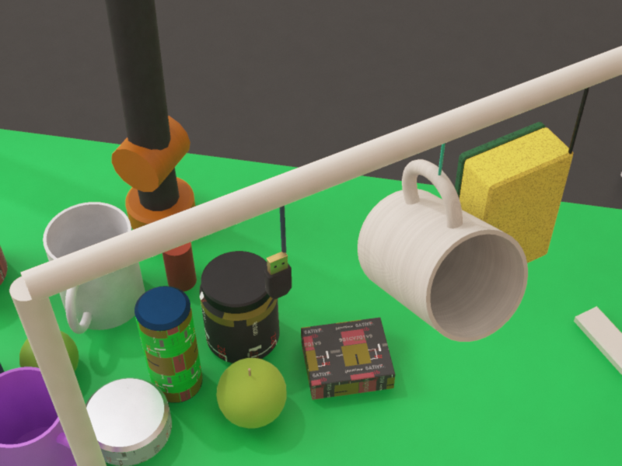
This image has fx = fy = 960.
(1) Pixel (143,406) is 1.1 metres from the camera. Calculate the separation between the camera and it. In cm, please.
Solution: 110 centimetres
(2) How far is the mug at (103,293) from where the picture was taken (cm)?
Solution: 117.2 centimetres
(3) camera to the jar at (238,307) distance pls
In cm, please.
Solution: 110 centimetres
